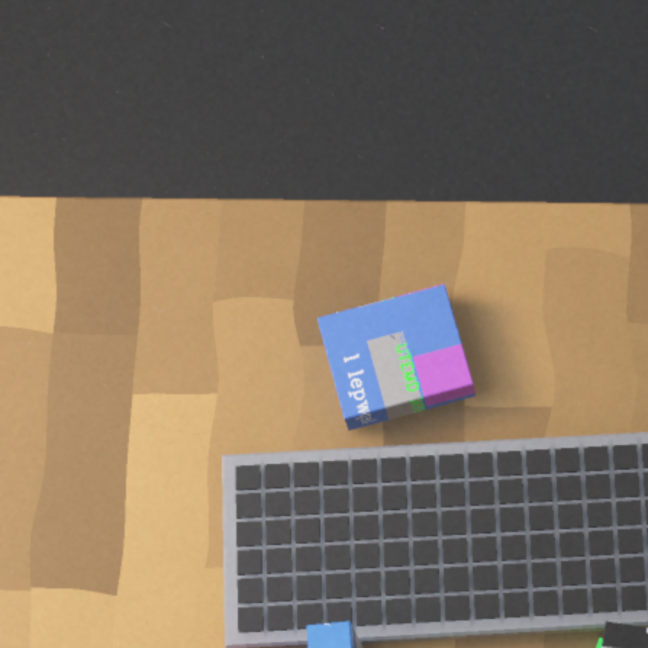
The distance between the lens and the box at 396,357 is 1.6 metres.
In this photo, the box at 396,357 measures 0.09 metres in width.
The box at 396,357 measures 0.09 metres across.
